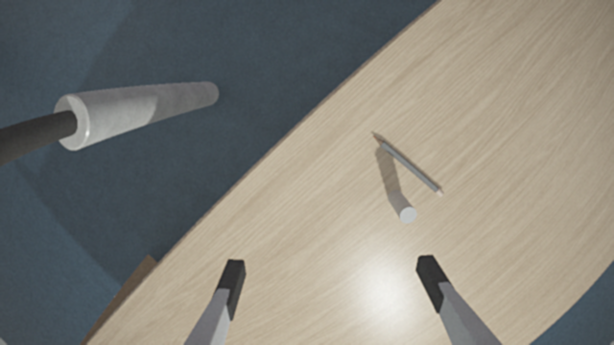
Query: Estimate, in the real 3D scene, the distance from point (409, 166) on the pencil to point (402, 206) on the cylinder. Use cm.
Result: roughly 6.3 centimetres
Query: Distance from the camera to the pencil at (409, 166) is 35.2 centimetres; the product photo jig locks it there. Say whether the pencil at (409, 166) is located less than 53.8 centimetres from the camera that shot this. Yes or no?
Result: yes
